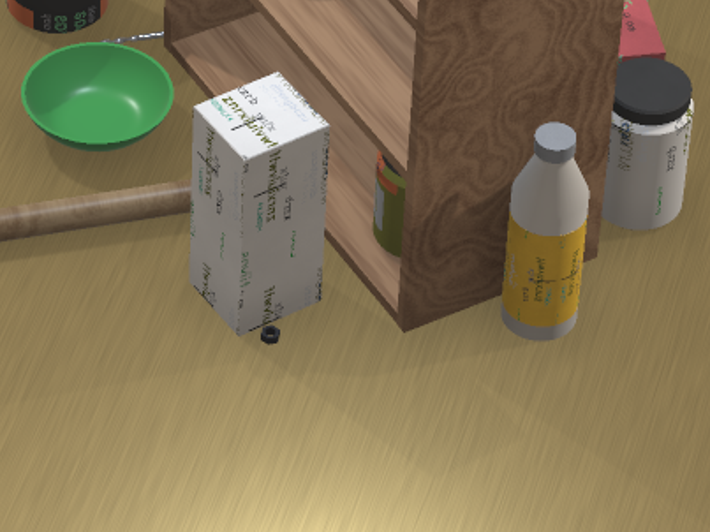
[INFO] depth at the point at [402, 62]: 11.4 feet.
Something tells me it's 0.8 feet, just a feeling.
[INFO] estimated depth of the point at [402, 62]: 11.4 feet.
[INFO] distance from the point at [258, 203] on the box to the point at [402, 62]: 0.6 feet.
